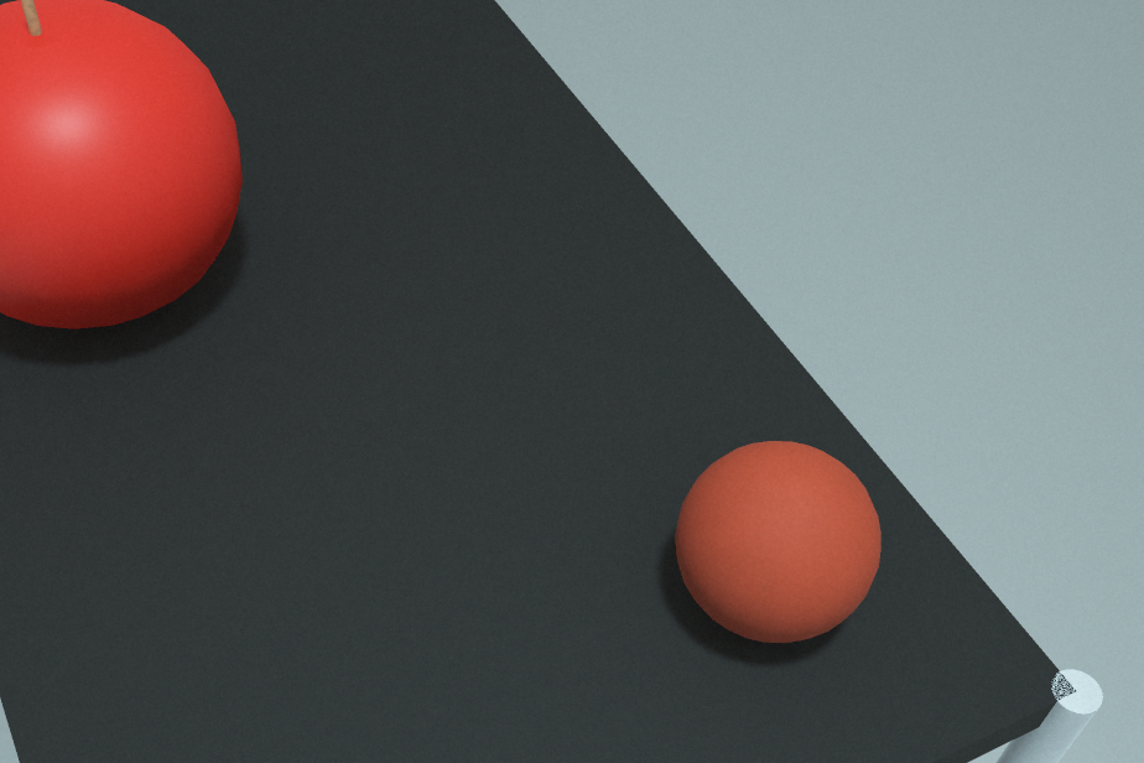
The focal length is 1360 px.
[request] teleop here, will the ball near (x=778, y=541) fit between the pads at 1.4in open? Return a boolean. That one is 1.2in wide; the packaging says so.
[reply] True
